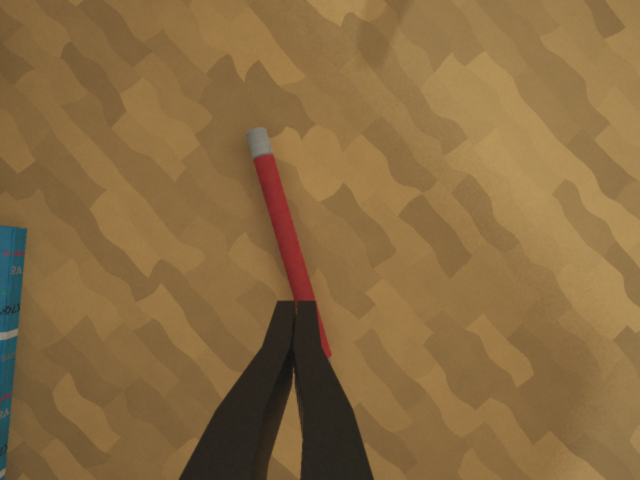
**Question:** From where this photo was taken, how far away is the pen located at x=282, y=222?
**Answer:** Around 8.3 in.

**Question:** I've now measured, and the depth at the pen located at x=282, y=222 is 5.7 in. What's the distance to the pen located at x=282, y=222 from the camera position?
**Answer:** It's 5.7 in.

